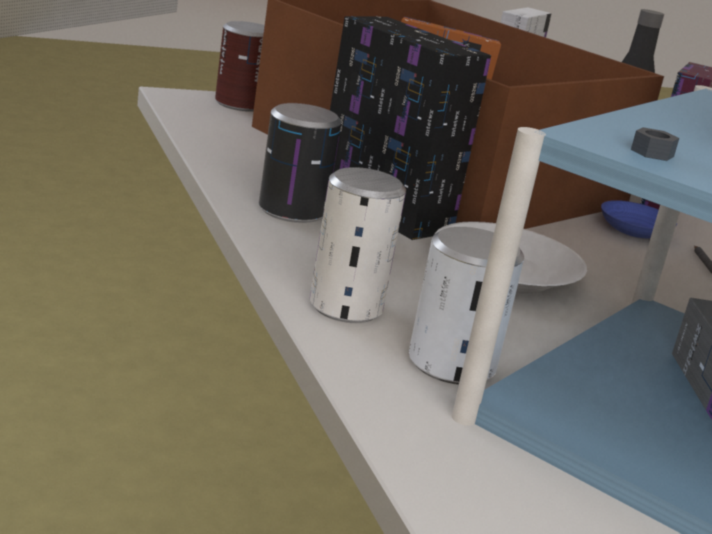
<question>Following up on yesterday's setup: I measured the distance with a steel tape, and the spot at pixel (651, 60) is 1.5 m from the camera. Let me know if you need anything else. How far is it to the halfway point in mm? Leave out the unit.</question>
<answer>750</answer>
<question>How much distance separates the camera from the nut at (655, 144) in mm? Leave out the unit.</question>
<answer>768</answer>
